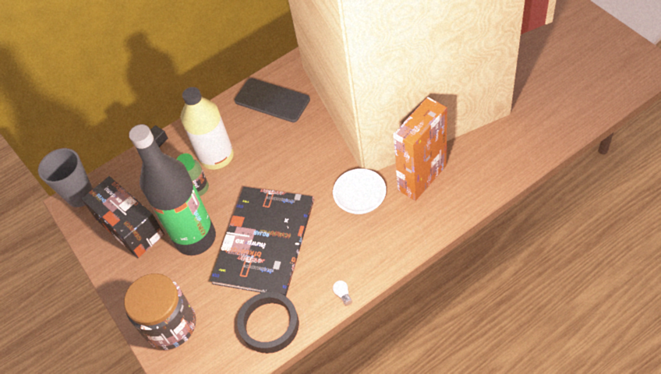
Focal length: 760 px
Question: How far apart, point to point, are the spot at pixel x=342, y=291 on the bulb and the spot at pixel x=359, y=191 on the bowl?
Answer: 20.4 centimeters

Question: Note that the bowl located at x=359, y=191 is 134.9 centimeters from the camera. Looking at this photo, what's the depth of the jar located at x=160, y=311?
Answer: 114.8 centimeters

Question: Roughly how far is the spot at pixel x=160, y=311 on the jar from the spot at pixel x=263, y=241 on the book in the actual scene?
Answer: 23.2 centimeters

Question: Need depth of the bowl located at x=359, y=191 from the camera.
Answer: 134.9 centimeters

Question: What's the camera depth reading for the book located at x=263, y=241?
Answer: 130.6 centimeters

